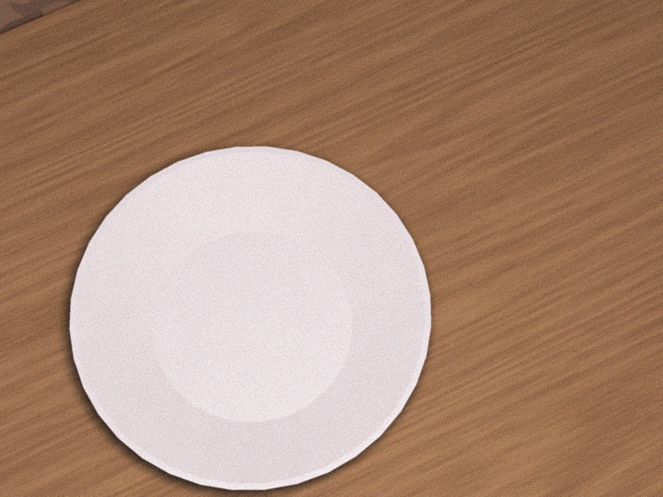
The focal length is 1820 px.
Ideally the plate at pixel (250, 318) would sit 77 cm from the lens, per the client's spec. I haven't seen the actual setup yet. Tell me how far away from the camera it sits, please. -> around 90.8 cm
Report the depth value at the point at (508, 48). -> around 96.3 cm
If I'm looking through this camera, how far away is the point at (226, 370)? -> around 89.9 cm
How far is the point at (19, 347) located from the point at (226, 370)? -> around 10.5 cm
